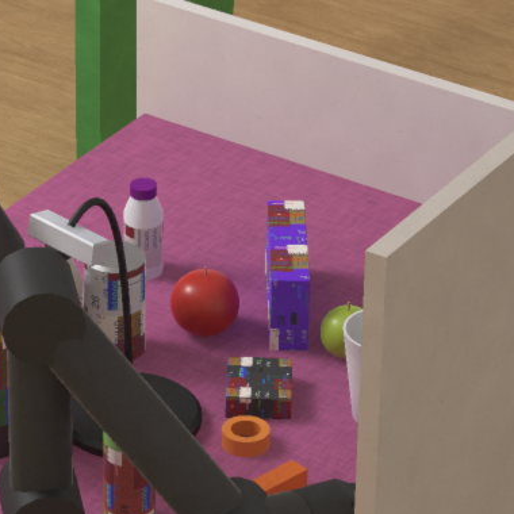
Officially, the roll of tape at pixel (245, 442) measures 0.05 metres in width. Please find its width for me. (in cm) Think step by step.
Actual span = 5.0 cm (your figure)
So the width is 5.0 cm.
